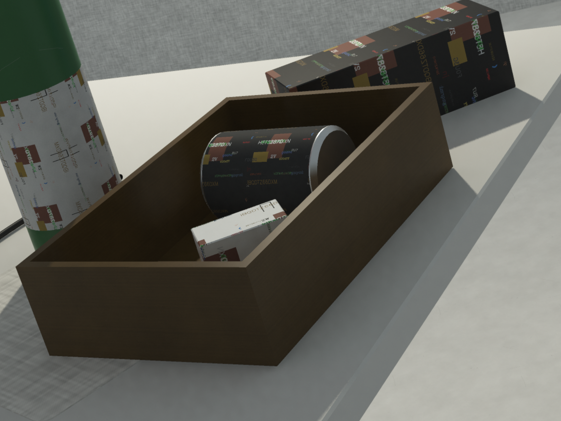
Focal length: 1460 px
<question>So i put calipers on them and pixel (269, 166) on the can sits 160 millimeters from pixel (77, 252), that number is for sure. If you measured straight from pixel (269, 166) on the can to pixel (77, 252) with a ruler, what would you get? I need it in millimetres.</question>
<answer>160 millimeters.</answer>
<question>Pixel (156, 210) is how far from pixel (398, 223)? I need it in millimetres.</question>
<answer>Roughly 197 millimeters.</answer>
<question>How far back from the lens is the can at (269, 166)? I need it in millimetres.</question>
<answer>Roughly 1111 millimeters.</answer>
